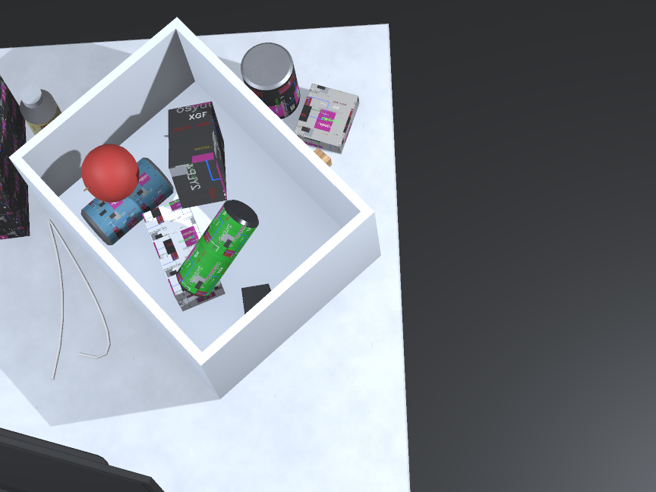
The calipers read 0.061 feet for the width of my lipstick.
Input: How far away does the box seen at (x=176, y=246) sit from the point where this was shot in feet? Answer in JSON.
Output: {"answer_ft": 7.2}
